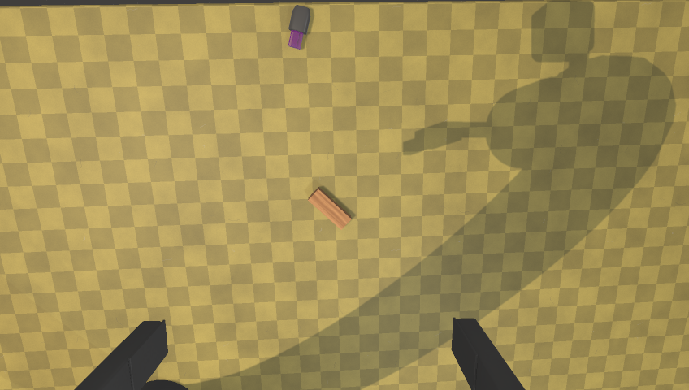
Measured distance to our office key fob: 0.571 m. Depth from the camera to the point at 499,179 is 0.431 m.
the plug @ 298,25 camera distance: 0.371 m
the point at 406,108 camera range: 0.407 m
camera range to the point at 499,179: 0.431 m
